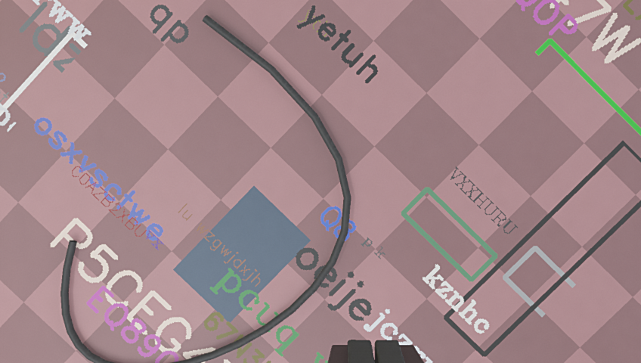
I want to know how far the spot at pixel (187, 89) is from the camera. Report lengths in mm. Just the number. 364
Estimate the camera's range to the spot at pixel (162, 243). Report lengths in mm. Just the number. 372
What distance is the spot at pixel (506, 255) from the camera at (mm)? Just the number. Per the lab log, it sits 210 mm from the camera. 210
